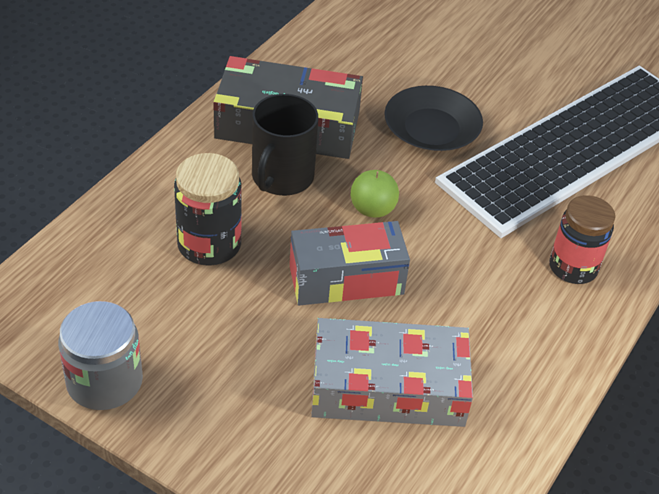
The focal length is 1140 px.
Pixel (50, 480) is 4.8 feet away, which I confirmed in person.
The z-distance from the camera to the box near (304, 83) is 4 feet.
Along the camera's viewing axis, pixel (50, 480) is 4.8 feet out.
